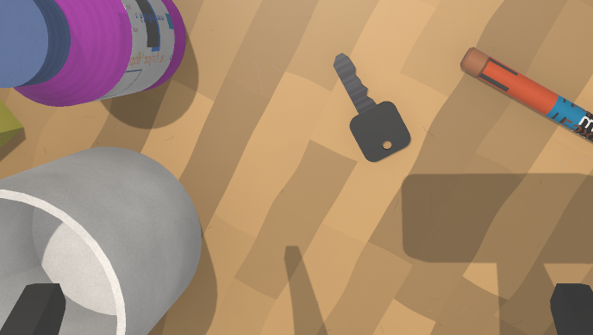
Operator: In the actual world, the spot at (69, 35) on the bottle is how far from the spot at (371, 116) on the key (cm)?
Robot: 12.5
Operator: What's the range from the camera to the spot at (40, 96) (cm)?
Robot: 21.6
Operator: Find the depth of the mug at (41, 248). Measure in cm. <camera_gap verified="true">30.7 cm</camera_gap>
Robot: 30.7
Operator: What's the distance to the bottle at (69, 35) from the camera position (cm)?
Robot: 19.9
